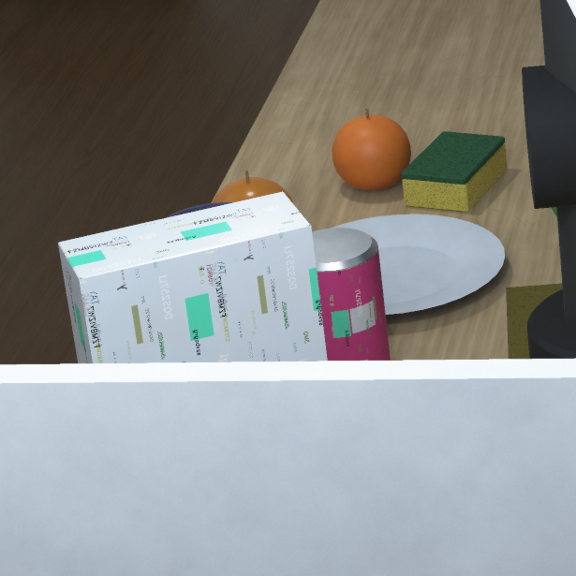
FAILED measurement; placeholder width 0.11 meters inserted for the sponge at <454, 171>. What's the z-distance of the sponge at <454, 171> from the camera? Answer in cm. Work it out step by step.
Actual size ≈ 8.4 cm
Edge pixels: (407, 167), (500, 175)
Size in the image = √((500 - 407)² + (175 - 167)²) = 93 px
Focal length ≈ 2510 px
Distance = focal length · actual size / size in the image = 2510 · 8.4 / 93 = 226.7 cm
